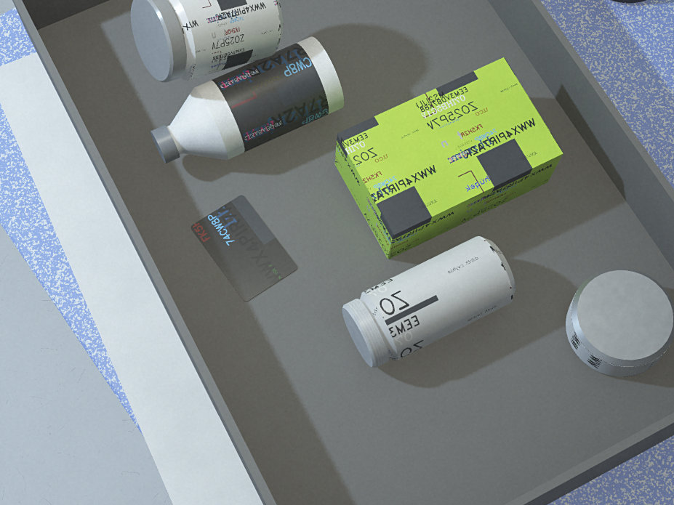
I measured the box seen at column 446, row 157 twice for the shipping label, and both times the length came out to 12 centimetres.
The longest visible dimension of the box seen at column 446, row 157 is 12 centimetres.
